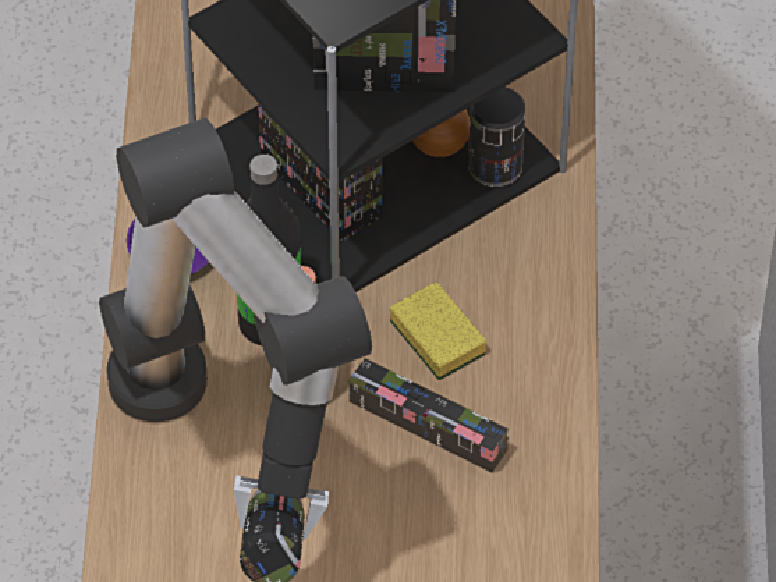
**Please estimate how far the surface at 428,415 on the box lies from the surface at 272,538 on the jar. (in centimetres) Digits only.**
39

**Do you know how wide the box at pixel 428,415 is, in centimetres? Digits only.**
5

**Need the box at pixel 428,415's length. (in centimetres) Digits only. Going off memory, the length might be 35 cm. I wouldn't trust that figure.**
20

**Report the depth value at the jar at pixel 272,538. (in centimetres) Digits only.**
373

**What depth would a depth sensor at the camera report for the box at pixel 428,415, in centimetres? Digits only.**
406

